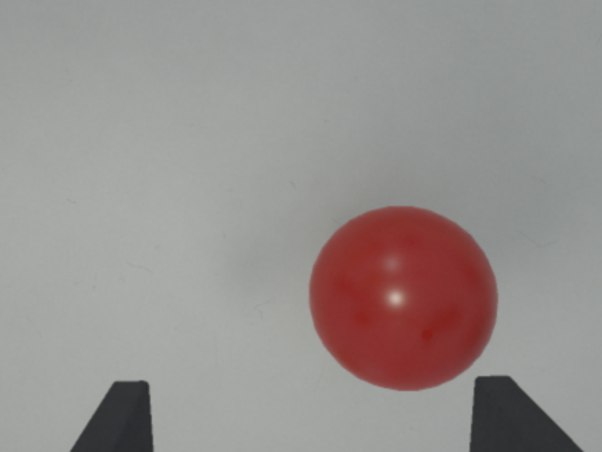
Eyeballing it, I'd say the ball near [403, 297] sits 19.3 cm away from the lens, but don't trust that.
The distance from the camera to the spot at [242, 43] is 19 cm.
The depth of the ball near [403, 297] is 14.7 cm.
